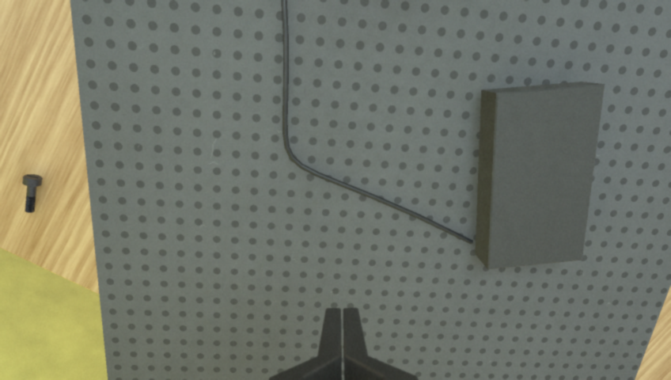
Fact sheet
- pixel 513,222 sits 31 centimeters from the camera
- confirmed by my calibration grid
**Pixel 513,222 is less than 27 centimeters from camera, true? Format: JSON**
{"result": false}

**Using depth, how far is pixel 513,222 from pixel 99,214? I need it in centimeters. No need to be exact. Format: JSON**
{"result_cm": 31}

